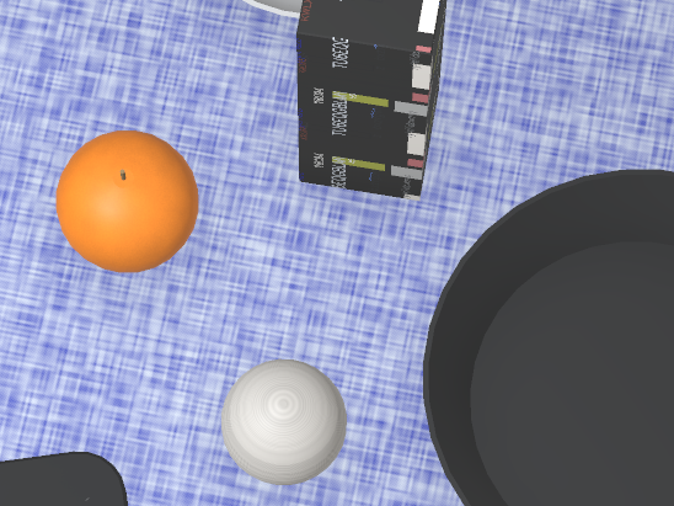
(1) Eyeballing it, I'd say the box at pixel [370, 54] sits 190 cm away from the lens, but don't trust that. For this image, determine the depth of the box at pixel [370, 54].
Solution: 160 cm
